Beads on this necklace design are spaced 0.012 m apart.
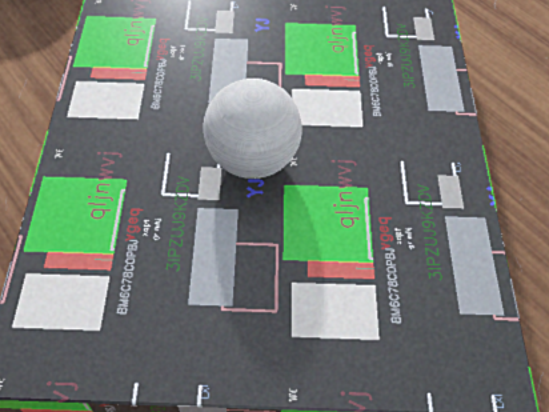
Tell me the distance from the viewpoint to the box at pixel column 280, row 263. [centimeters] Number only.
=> 25
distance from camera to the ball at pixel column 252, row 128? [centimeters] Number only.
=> 24.1
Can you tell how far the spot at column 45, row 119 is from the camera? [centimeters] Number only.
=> 34
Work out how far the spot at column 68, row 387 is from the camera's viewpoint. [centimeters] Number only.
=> 22
